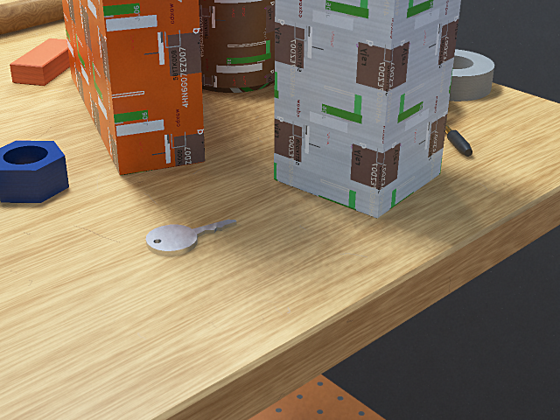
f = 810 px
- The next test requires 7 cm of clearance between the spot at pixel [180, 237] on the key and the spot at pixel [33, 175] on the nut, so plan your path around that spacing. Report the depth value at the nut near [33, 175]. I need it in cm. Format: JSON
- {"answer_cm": 44}
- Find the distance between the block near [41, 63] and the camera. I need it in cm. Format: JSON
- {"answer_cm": 60.3}
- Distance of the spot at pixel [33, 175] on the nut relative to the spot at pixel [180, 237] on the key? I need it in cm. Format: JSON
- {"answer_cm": 9.4}
